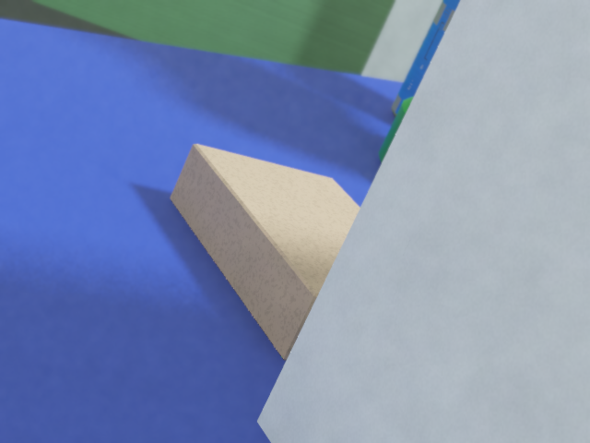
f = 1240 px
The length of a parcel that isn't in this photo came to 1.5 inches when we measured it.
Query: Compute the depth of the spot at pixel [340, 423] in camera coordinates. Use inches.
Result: 11.8
